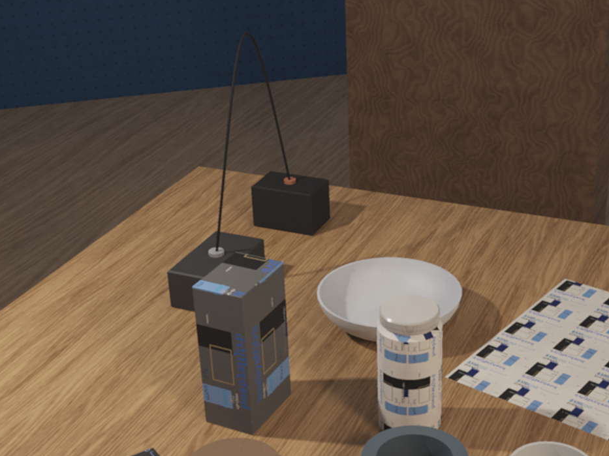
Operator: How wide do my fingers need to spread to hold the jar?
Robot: 0.067 m.
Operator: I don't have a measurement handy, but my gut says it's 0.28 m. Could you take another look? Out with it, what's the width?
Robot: 0.067 m.
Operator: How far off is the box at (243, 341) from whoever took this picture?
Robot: 1.147 m.
